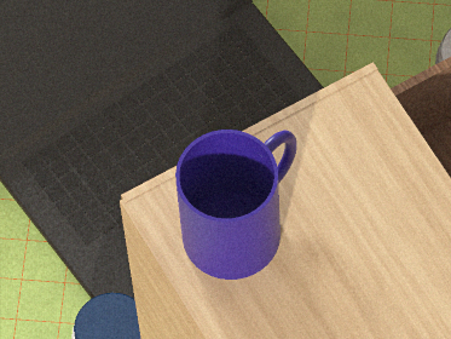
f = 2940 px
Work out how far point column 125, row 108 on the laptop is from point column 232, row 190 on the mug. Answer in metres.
0.54m.
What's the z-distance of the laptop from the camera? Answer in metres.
2.93m.
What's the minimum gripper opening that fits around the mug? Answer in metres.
0.08m.
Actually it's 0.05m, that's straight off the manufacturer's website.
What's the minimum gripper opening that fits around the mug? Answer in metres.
0.05m.
